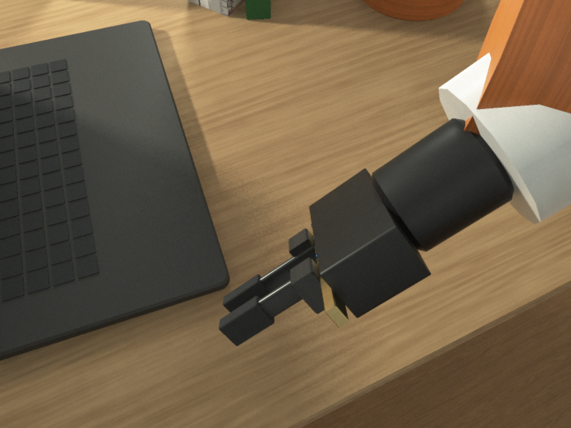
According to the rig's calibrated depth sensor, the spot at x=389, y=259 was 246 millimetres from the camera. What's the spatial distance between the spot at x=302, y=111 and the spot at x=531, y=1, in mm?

Straight line: 365 millimetres.

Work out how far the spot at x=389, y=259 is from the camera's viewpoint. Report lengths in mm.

Using the given value, 246 millimetres.

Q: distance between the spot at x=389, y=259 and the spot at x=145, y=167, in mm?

It comes to 329 millimetres.

